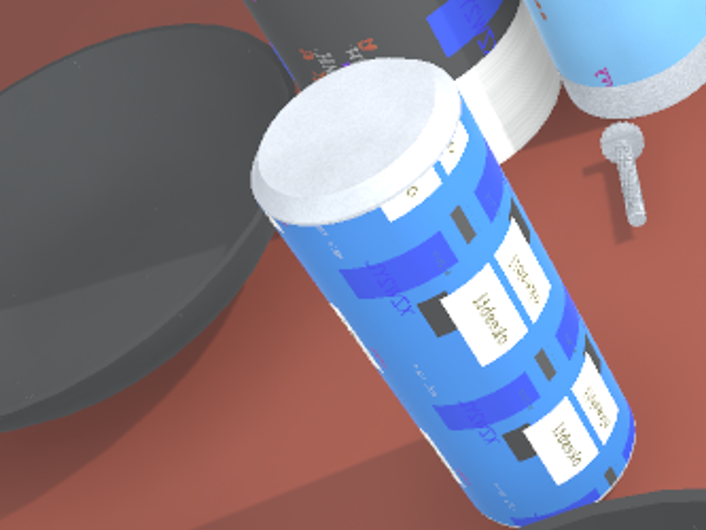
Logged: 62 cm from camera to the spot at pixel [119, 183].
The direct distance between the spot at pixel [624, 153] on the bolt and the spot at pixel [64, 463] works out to 22 cm.
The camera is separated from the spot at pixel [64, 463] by 53 cm.
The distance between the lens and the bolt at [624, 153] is 49 cm.
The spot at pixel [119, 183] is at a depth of 62 cm.
